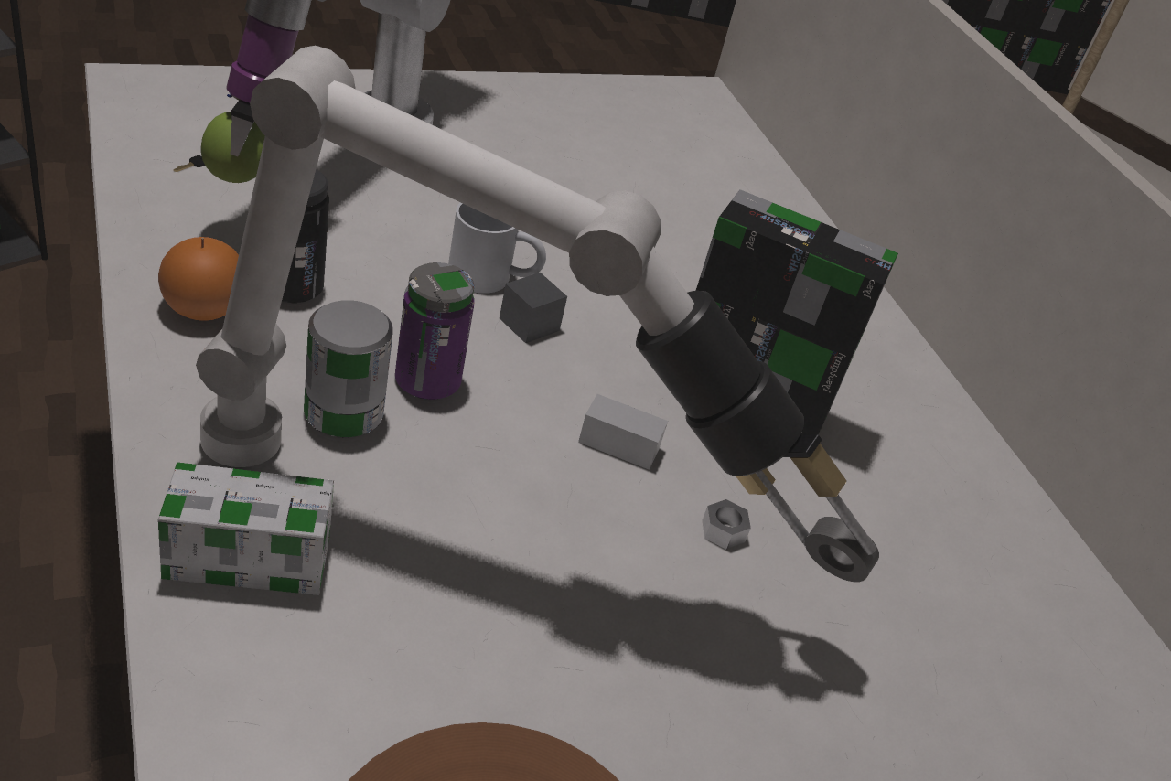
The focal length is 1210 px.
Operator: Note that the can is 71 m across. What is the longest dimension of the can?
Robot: About 126 millimetres
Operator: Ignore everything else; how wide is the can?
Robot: That 71 m doesn't fit this picture. I'd estimate 71 millimetres.
